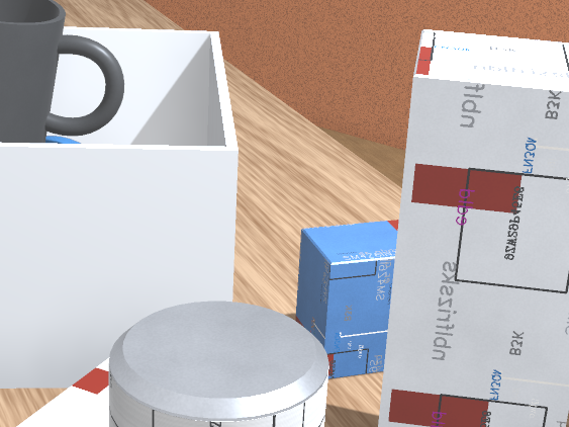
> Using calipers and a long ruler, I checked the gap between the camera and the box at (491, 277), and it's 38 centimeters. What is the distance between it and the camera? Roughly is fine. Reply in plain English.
38 centimeters, going by the figure you gave.
